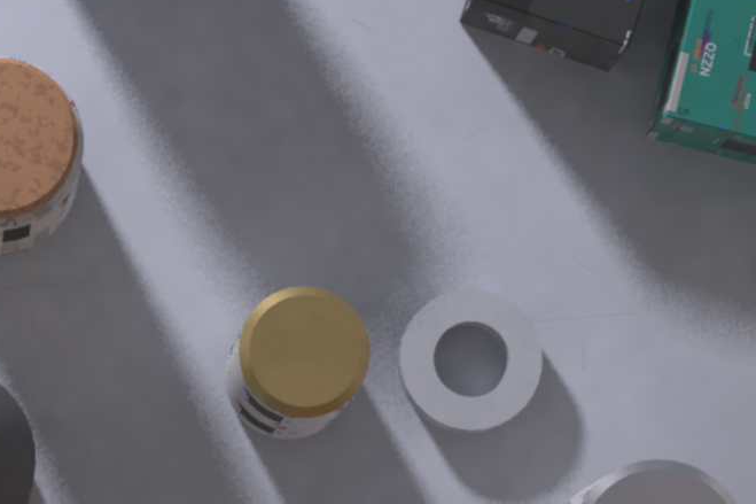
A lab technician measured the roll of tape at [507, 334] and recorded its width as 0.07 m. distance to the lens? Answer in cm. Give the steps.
Physical span = 7.0 cm, as given
Endpoints: (418, 412), (520, 310)
Span in the image = √((520 - 418)² + (412 - 310)²) = 144 px
Focal length ≈ 6030 px
Distance from the camera = focal length × physical span / span in the image = 6030 × 7.0 / 144 = 293.1 cm
